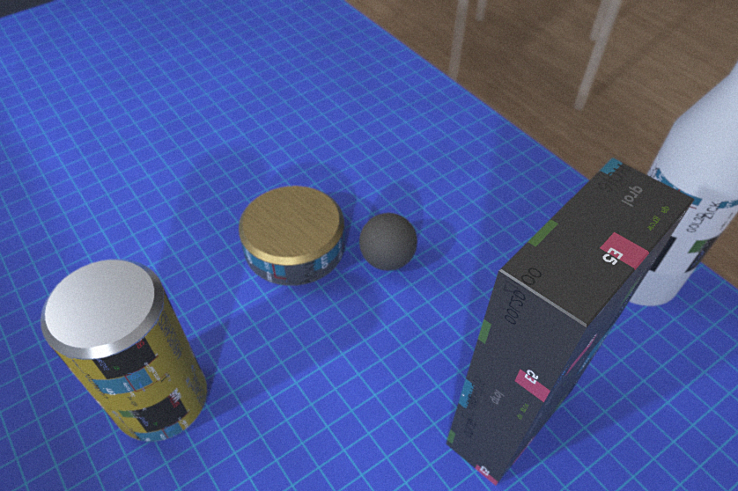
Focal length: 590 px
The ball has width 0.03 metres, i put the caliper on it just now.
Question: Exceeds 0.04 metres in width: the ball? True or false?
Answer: false

